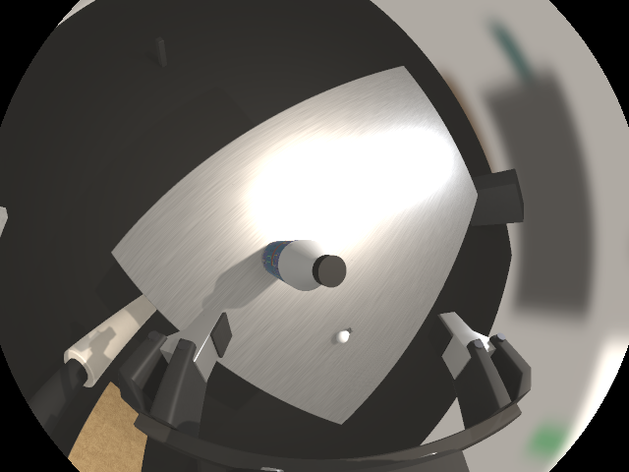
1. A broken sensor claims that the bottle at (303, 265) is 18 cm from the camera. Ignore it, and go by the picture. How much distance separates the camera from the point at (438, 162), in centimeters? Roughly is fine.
61
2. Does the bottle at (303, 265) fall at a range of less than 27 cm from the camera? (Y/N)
Y
